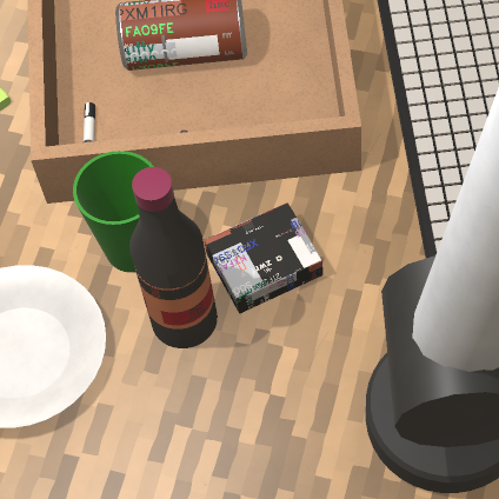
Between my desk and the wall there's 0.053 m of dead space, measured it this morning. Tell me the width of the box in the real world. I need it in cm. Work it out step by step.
Depth ≈ 127.4 cm
Opposite edges: (220, 277), (307, 237)
Apparent span = √((307 - 220)² + (277 - 237)²) = 96 px
Focal length ≈ 1410 px
Physical span = depth × apparent span / focal length = 127.4 × 96 / 1410 = 8.7 cm
